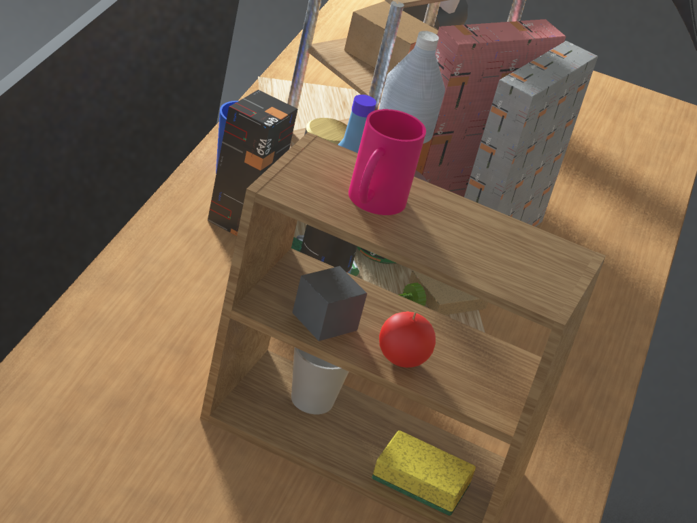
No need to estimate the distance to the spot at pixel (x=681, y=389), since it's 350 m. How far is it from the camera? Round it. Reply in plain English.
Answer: That 350 m doesn't fit this picture. I'd estimate 350 cm.
